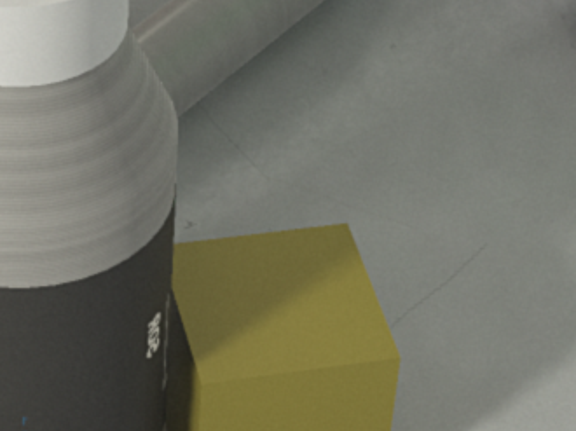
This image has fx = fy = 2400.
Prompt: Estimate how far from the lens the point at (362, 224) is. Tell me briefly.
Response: About 43.6cm.

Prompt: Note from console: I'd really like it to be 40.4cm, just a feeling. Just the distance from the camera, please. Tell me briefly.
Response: Looks like 43.6cm.

